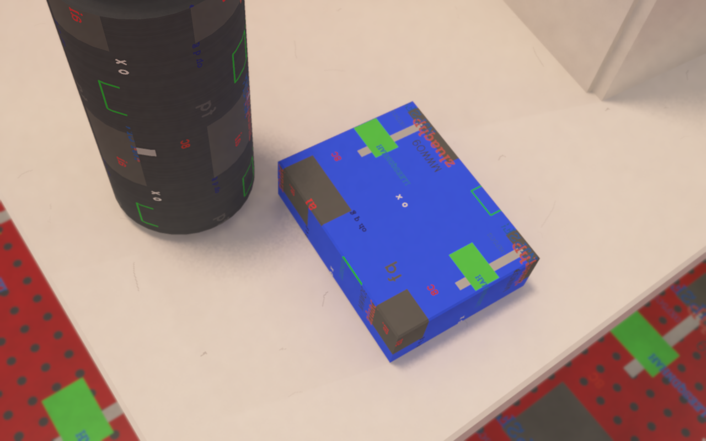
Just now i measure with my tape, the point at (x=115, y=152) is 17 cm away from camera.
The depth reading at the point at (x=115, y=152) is 17 cm.
